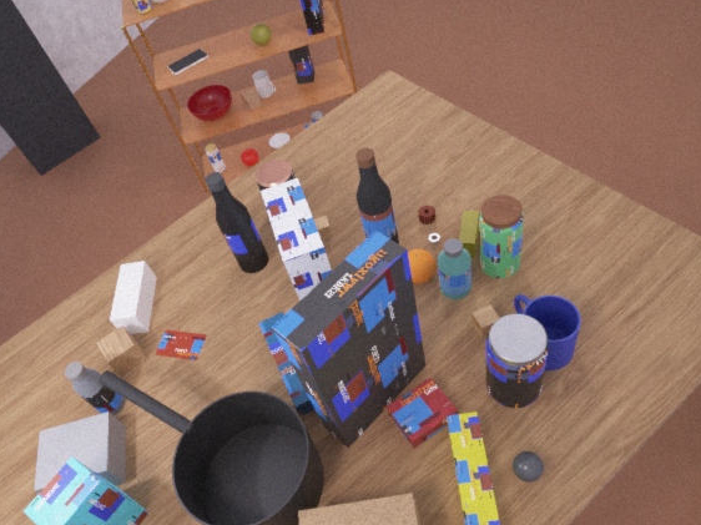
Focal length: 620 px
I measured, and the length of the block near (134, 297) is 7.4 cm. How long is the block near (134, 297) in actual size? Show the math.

Actual span = 7.4 cm (from the question)
Answer: 7.4 cm
